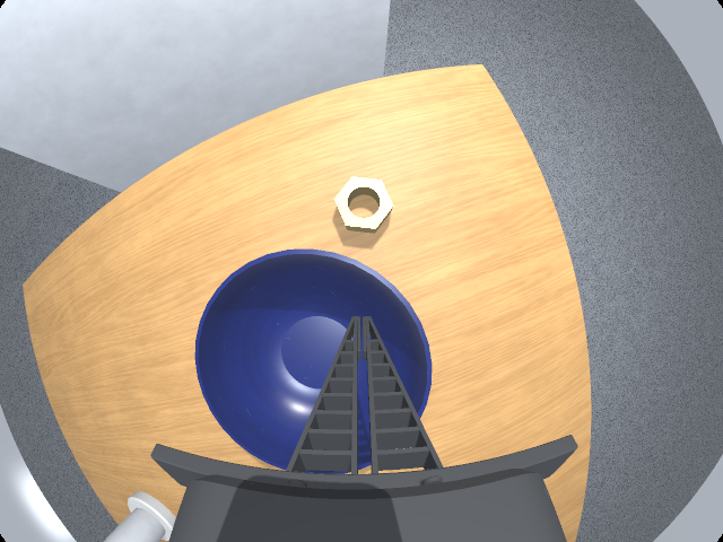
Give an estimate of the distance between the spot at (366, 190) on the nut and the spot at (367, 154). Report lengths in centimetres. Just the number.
4
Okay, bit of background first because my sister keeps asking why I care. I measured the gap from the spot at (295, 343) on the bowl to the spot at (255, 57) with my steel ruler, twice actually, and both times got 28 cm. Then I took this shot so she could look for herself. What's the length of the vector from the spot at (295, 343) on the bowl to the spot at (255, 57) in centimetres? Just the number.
28
